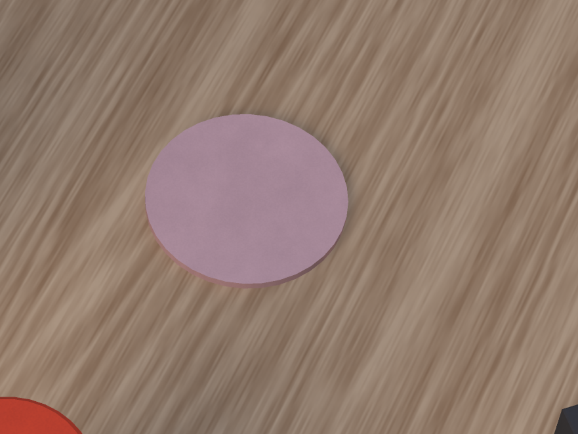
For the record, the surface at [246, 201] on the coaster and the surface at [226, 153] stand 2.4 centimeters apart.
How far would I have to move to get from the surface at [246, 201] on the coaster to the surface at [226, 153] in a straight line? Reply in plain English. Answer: The answer is 2.4 centimeters.
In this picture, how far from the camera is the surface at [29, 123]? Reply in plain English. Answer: 94.7 centimeters from the camera.
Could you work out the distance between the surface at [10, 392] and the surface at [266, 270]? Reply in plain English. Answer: 11 centimeters
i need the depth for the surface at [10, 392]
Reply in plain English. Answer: It's 88 centimeters away.
